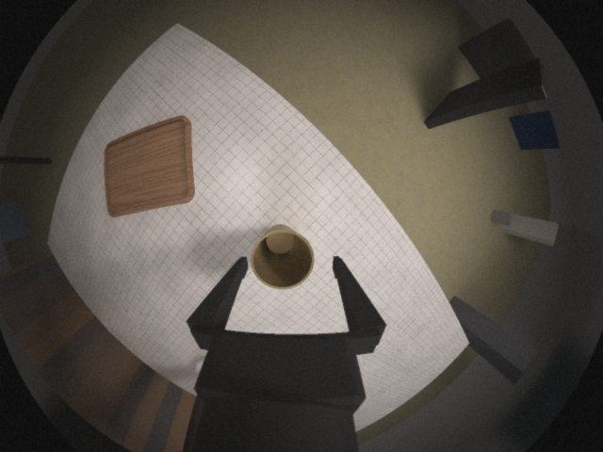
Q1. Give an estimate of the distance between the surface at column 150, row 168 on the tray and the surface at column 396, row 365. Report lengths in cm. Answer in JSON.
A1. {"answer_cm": 73.8}

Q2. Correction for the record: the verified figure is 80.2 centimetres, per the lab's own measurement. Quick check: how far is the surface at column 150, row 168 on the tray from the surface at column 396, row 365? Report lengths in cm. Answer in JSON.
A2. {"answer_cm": 80.2}

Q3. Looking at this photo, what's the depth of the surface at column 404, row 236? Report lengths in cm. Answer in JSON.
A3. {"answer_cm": 37.1}

